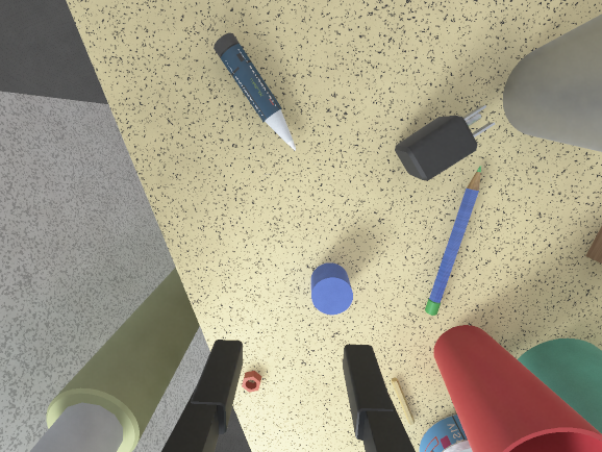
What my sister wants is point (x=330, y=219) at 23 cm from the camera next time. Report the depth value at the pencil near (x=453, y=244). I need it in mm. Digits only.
264
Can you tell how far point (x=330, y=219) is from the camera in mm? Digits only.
269
